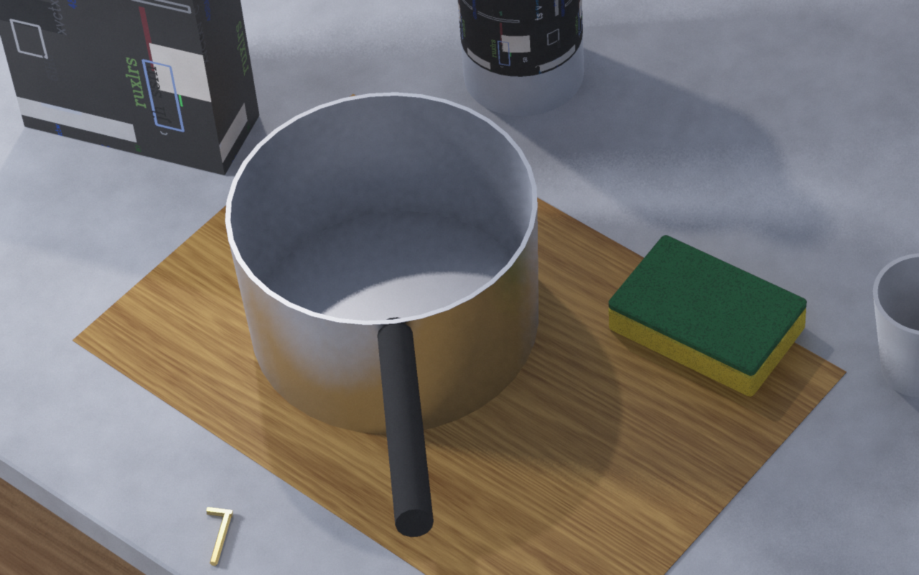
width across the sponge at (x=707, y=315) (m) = 0.08
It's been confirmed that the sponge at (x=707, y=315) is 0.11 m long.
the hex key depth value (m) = 1.55
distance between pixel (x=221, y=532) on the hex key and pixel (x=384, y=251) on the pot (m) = 0.24
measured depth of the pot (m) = 1.69
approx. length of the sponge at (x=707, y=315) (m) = 0.11
